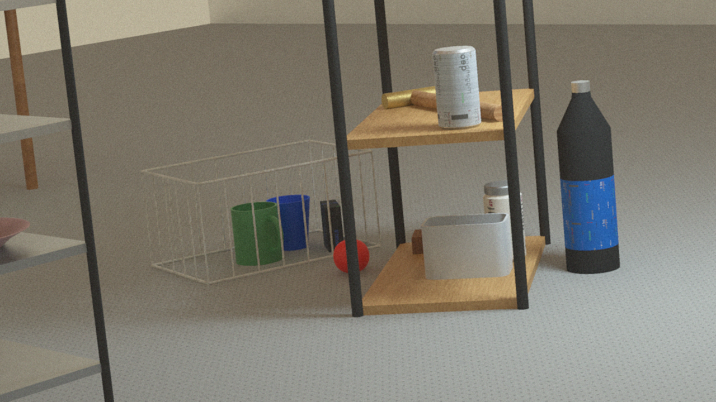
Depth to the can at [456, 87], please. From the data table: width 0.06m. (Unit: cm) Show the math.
Real span = 6.0 cm (from the question)
Edges: (435, 89), (477, 86)
Apparent span = √((477 − 435)² + (89 − 86)²) = 42 px
Focal length ≈ 1850 px
Distance = focal length × real span / apparent span = 1850 × 6.0 / 42 = 264.3 cm
